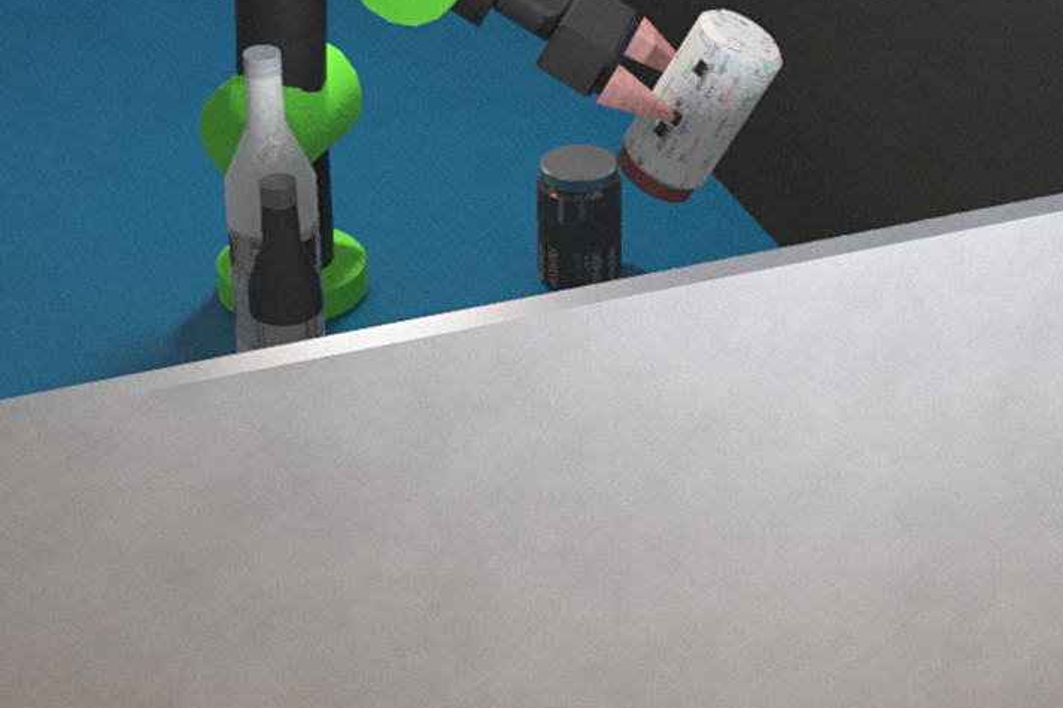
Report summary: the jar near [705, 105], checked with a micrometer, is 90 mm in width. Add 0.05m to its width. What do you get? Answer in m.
0.14m
